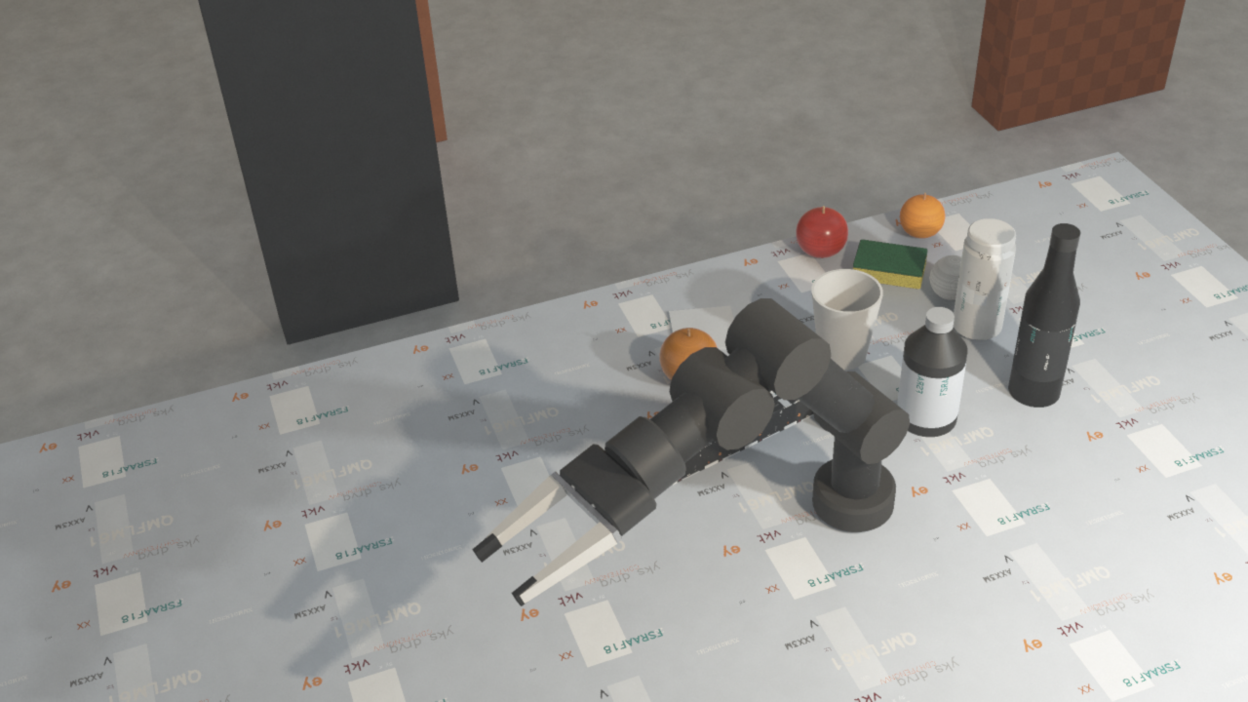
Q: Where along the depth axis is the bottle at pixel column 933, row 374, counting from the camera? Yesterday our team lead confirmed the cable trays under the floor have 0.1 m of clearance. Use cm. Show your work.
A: Real size: about 6.7 cm
Endpoints: (902, 368), (963, 375)
Size in the image = sqrt((963 - 902)^2 + (375 - 368)^2) = 61 px
Focal length: about 1440 px
Depth = focal length * real size / size in the image = 1440 * 6.7 / 61 = 158.2 cm
